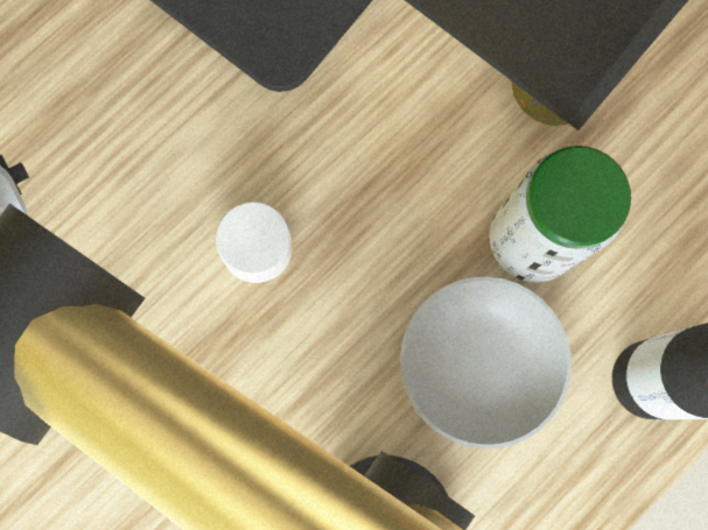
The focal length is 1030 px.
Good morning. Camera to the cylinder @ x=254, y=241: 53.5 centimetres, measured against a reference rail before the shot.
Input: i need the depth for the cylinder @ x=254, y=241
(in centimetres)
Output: 53.5 centimetres
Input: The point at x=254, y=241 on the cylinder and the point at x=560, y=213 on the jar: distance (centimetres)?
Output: 16.3 centimetres
